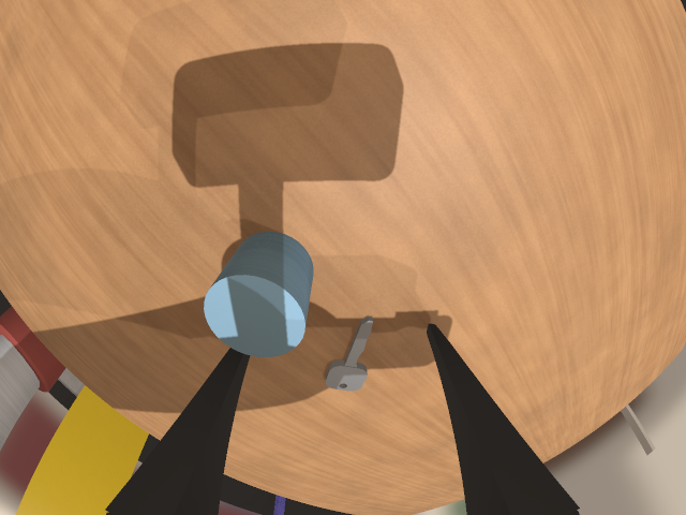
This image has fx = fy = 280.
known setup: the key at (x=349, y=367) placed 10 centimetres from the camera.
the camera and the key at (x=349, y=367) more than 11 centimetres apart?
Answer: No.
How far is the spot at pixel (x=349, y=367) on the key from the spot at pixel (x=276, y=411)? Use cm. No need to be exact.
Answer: 5 centimetres
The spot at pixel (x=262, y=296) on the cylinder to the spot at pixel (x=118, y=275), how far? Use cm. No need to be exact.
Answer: 7 centimetres
